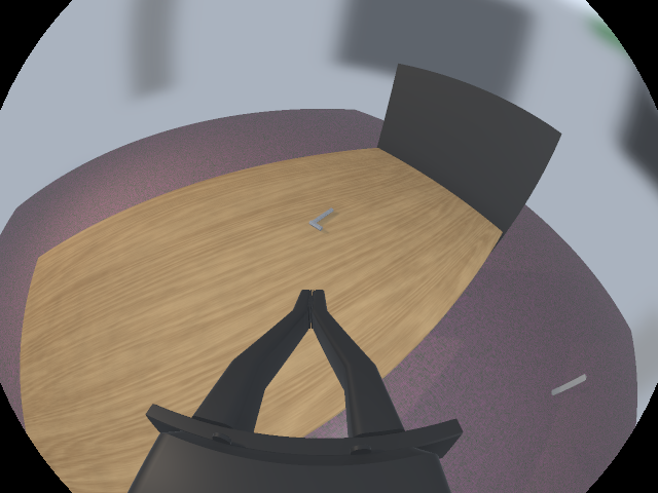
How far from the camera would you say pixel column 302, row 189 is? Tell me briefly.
Estimated at 530 mm.
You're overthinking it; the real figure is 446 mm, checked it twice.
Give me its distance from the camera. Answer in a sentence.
It's 446 mm, as stated.
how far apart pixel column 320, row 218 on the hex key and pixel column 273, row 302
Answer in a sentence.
I get 174 mm.
